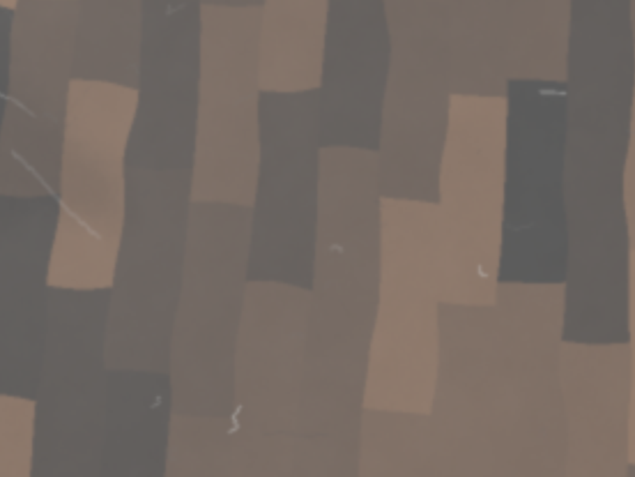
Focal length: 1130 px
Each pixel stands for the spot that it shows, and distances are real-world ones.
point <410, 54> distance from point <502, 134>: 2.9 centimetres
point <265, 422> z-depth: 24.7 centimetres
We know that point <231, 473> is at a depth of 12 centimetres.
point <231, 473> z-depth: 12 centimetres
